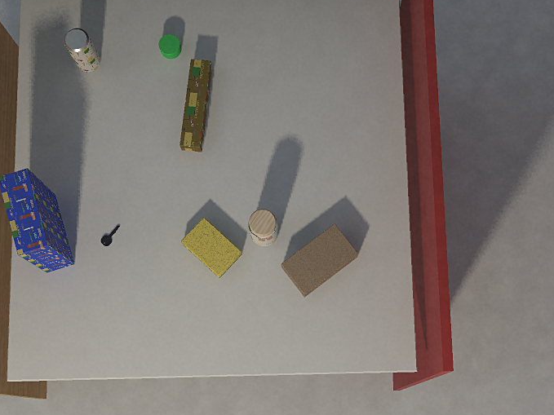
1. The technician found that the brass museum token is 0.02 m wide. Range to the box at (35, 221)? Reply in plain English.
The z-distance from the camera to the box at (35, 221) is 1.97 m.
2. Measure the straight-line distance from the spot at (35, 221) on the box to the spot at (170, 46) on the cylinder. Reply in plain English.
The straight-line distance between the spot at (35, 221) on the box and the spot at (170, 46) on the cylinder is 0.53 m.
